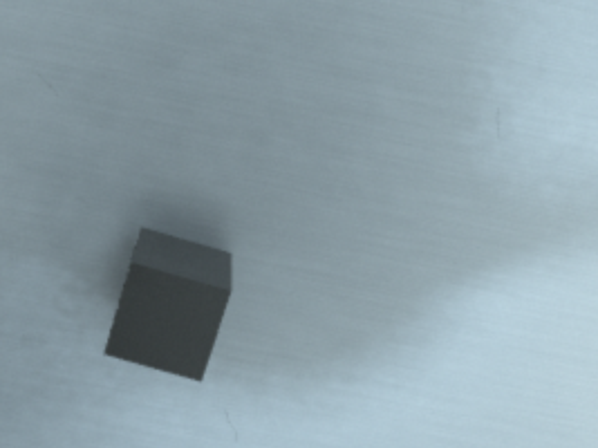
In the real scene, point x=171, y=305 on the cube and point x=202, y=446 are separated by 53 mm, point to point.
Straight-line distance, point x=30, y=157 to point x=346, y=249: 77 mm.
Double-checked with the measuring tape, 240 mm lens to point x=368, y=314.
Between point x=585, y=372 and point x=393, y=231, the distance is 61 mm.
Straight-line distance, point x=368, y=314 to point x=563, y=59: 76 mm.
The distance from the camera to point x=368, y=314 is 240 mm.
